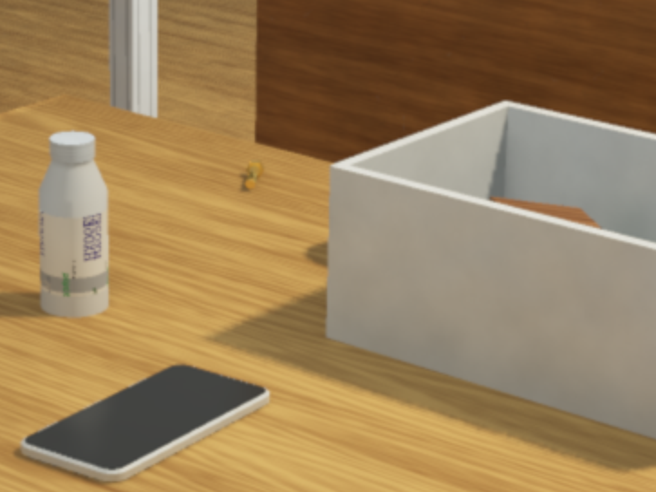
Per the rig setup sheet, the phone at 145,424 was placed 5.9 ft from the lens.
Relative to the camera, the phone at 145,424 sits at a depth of 5.9 ft.
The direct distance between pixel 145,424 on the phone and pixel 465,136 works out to 1.4 ft.
